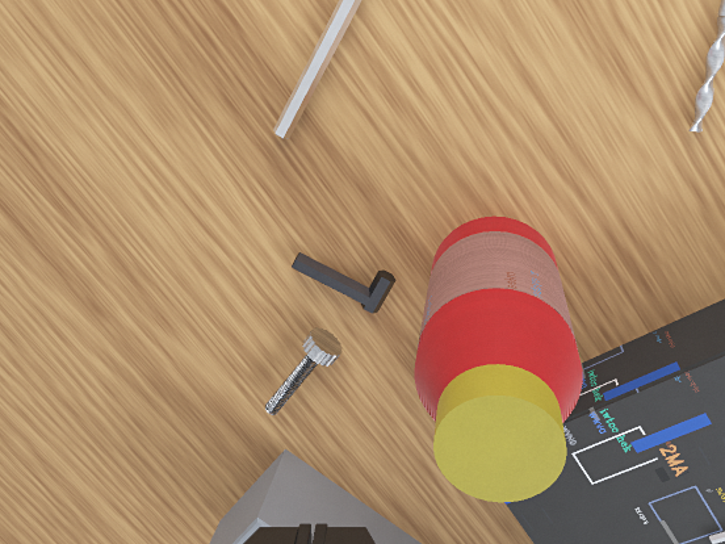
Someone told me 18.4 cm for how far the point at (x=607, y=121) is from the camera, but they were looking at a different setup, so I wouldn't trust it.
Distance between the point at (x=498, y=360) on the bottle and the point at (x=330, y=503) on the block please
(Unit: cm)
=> 14.8
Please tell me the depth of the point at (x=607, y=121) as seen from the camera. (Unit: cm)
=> 21.9
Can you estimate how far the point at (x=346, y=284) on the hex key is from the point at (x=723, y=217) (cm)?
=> 12.9
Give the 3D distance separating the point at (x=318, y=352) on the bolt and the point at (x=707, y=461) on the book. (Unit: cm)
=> 13.8
